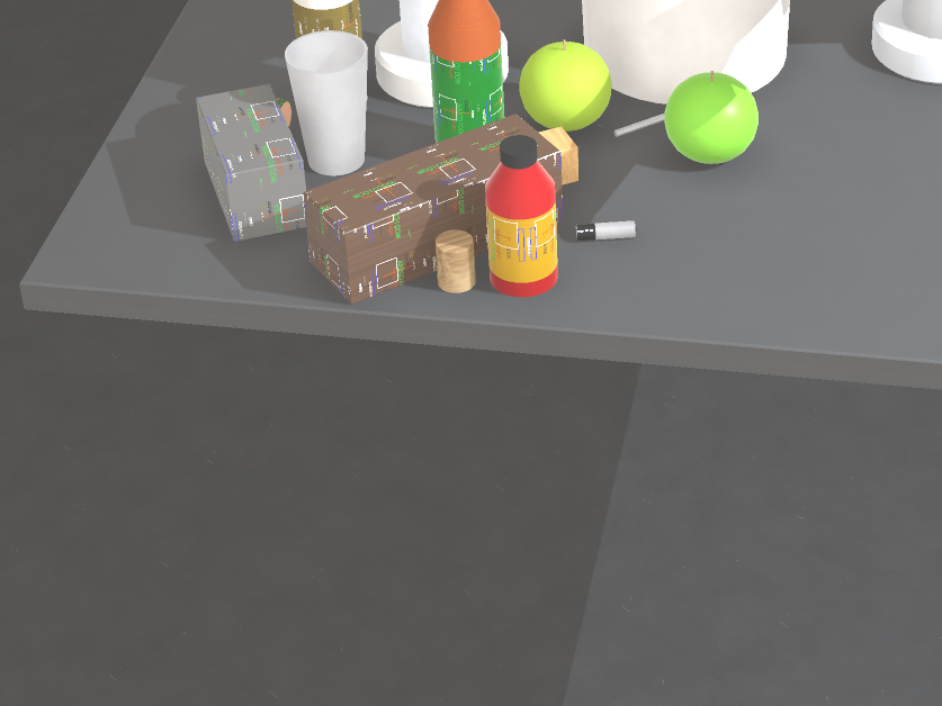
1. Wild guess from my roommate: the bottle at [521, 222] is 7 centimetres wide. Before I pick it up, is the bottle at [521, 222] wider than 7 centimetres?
nope
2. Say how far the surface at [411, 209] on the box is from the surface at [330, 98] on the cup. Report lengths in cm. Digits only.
17
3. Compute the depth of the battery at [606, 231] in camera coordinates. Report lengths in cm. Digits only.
201
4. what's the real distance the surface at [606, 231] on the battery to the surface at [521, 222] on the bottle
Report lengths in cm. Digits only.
12
